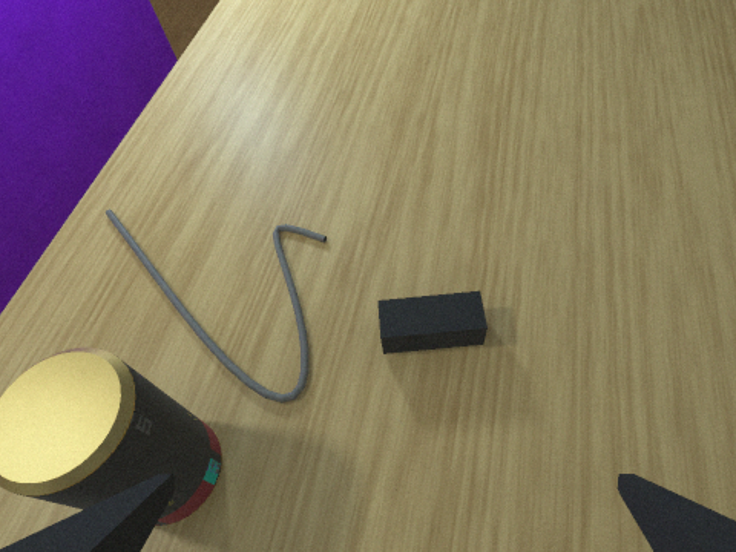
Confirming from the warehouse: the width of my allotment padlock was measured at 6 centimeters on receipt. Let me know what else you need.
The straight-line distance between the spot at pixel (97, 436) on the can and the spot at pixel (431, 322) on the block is 20 centimeters.
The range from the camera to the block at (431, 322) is 33.3 centimeters.
